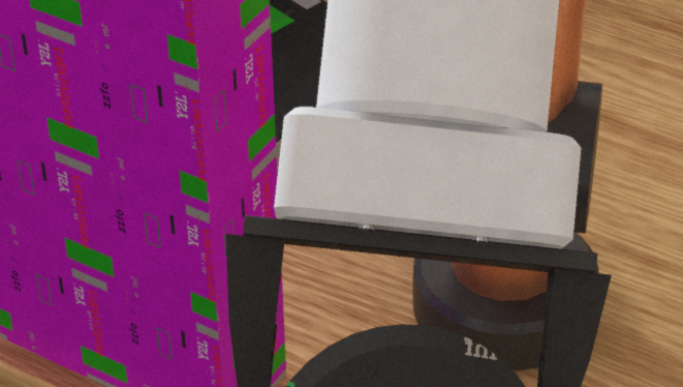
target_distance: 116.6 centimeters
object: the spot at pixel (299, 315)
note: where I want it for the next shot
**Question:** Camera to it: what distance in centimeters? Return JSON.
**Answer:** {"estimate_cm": 102.4}

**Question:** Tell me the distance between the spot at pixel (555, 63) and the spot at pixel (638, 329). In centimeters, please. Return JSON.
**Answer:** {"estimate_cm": 18.8}

